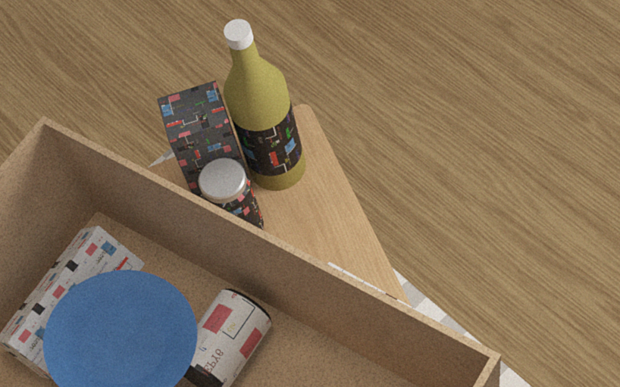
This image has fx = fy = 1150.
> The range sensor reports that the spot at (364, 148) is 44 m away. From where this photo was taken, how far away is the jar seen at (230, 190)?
1.37 m
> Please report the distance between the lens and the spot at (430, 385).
1.33 m
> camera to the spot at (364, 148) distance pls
About 2.39 m, going by the photo. Is 44 m a typo?
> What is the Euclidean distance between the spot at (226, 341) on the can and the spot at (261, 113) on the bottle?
0.27 m
